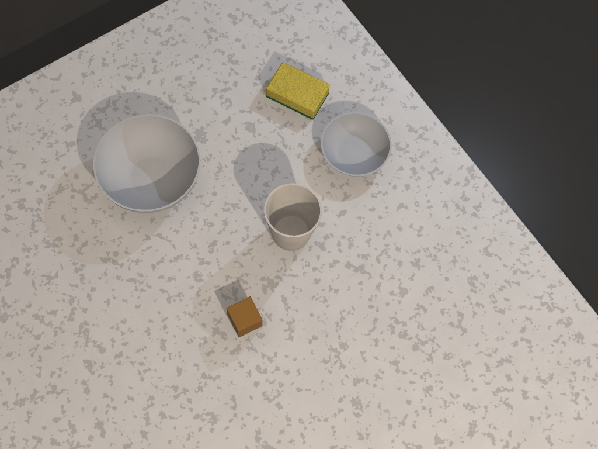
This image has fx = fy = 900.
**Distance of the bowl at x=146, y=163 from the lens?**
1.44 metres

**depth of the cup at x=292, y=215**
1.42 metres

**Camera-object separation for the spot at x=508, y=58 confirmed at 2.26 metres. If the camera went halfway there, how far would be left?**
1.13 metres

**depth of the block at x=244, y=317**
1.32 metres

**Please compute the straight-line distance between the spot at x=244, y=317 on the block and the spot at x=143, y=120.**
0.36 metres

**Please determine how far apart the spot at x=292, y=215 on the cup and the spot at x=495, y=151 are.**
0.91 metres

